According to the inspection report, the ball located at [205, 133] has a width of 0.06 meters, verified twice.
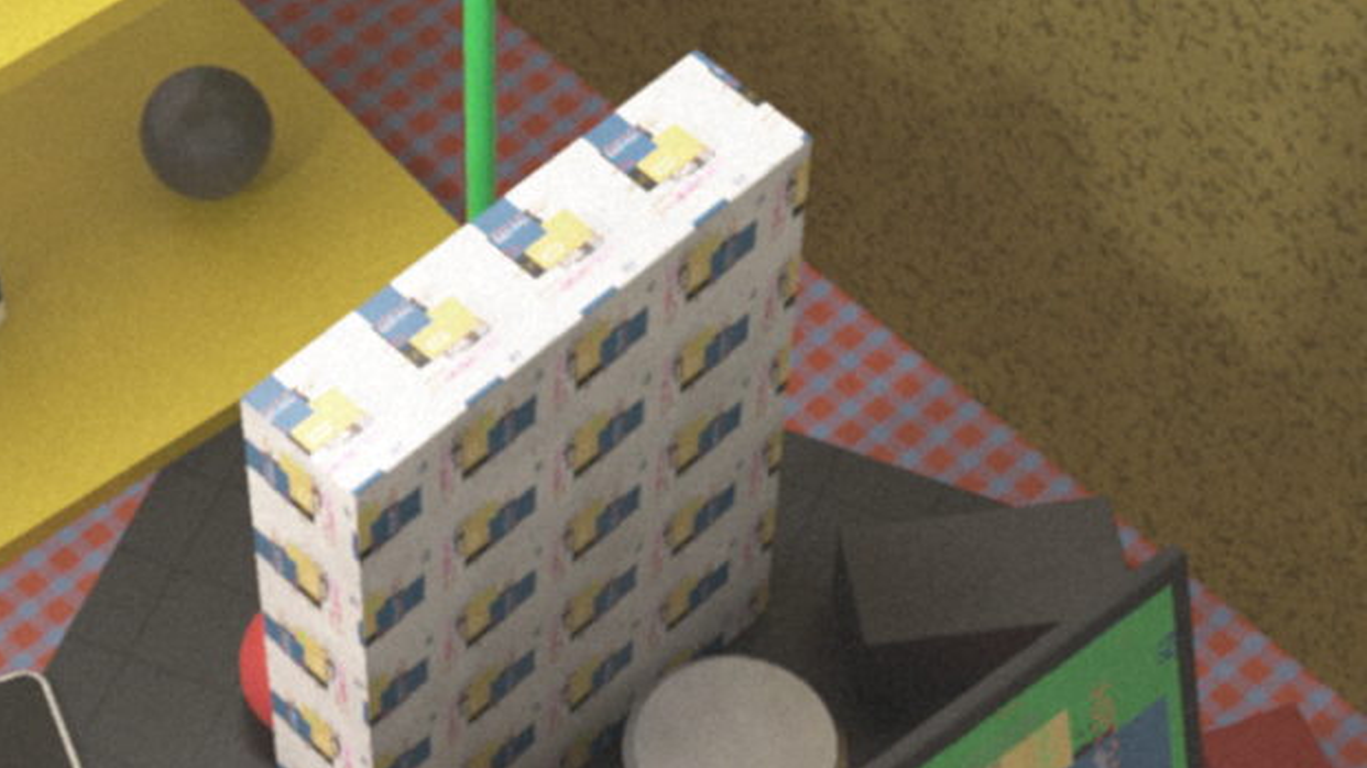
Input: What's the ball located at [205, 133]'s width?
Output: 0.06 meters wide.
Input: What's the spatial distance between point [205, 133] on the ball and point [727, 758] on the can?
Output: I get 0.39 meters.
